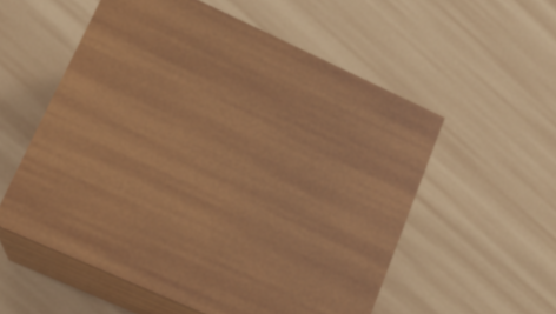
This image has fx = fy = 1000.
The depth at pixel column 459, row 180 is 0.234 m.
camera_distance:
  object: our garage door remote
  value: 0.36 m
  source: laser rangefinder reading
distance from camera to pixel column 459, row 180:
0.234 m
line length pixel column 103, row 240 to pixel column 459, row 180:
0.107 m
